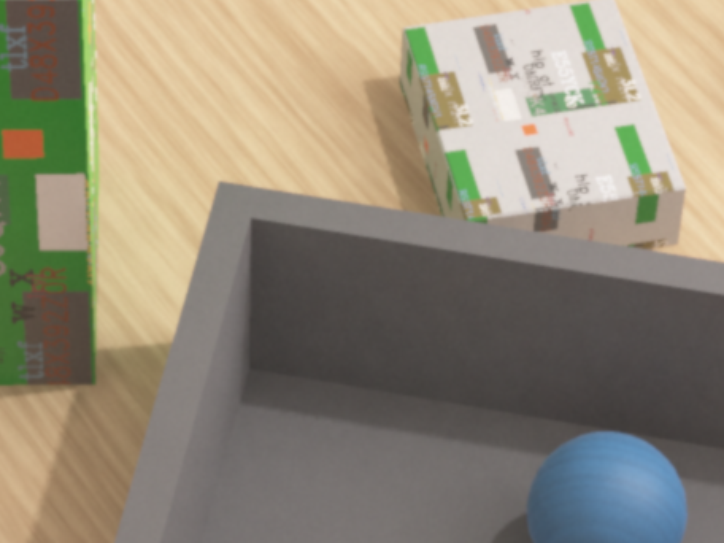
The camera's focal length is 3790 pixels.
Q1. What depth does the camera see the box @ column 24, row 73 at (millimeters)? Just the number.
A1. 1080

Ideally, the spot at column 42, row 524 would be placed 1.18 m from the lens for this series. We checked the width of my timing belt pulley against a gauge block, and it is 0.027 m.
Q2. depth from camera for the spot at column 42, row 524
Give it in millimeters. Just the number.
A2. 1155

